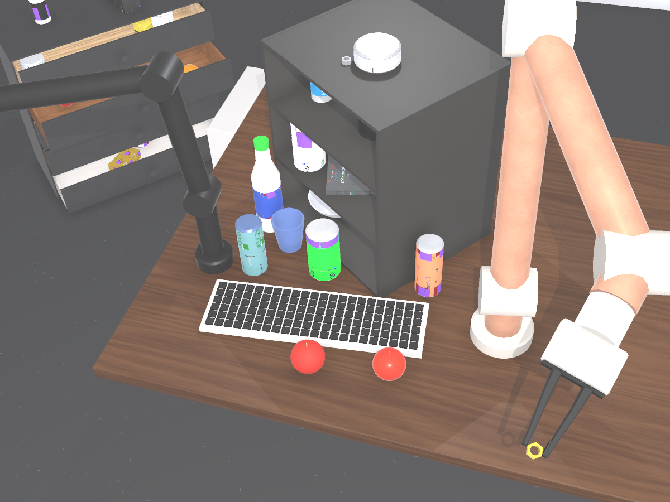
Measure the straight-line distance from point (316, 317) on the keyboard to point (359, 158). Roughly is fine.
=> 0.32 m
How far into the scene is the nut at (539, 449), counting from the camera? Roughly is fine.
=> 1.17 m
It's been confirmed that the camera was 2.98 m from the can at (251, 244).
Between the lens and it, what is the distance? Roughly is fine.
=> 2.98 m
